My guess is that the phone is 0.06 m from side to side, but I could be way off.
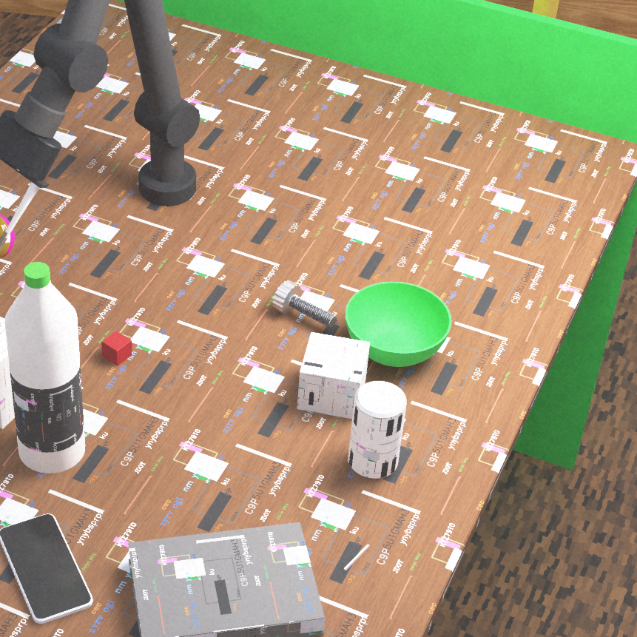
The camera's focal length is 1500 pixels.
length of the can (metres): 0.13
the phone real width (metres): 0.07
